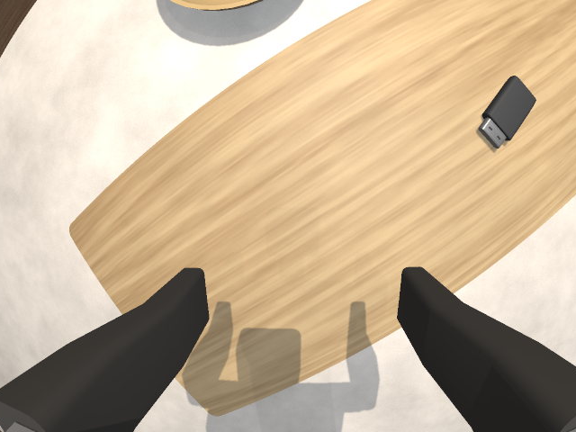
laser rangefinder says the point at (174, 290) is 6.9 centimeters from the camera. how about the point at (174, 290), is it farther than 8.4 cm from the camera nope
